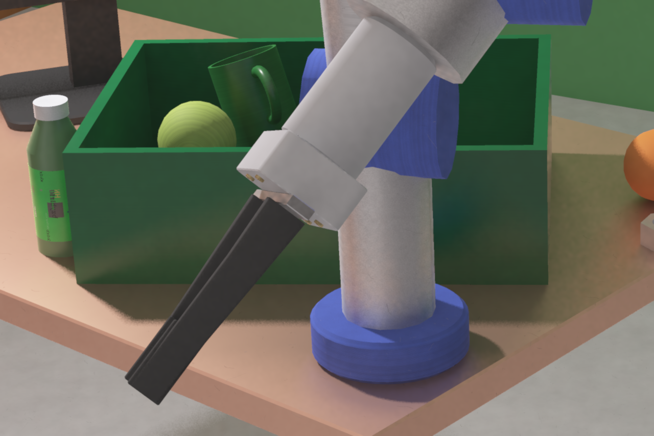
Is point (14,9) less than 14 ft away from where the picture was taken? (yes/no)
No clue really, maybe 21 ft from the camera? No.
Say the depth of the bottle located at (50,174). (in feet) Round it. Approx. 6 ft.
